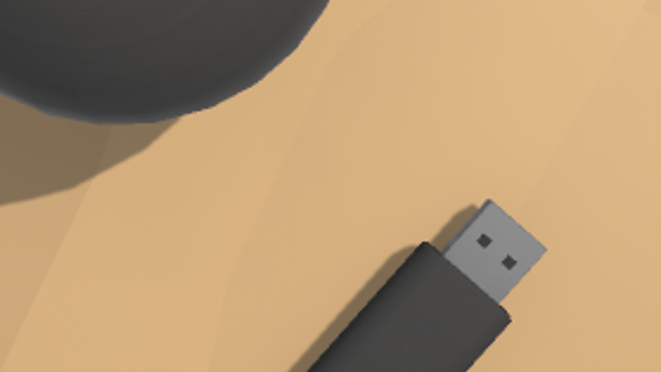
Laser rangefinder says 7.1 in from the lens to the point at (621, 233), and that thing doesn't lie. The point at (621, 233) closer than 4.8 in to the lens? No.
